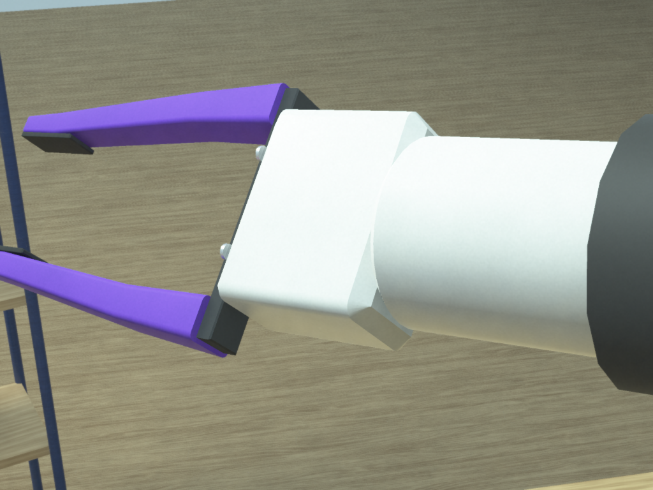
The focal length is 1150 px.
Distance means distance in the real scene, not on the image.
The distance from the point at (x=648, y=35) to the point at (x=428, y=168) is 397 cm.
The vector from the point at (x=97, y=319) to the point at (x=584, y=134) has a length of 153 cm.
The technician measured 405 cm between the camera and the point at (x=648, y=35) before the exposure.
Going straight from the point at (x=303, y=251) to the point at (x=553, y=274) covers 8 cm.
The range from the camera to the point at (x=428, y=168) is 31 cm.
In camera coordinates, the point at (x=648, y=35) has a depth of 405 cm.
